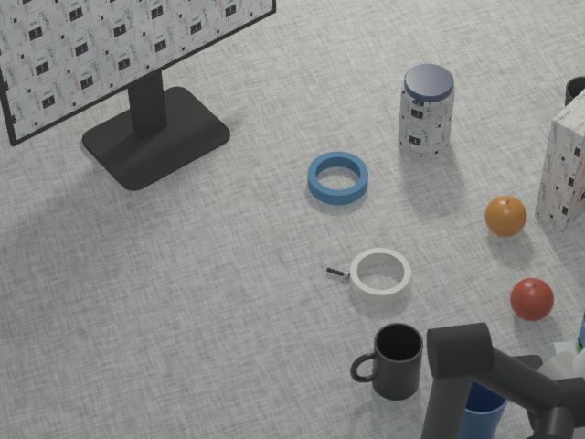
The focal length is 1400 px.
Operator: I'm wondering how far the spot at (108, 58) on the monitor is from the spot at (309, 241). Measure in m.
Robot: That's roughly 0.44 m.
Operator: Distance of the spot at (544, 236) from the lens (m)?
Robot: Close to 2.29 m.
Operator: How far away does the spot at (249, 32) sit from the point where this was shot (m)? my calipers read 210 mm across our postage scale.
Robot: I'd say 2.63 m.
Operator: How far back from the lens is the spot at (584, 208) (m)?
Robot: Close to 2.32 m.
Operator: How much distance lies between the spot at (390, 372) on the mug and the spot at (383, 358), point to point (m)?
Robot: About 0.03 m apart.
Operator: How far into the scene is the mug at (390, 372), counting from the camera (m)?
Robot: I'd say 2.03 m.
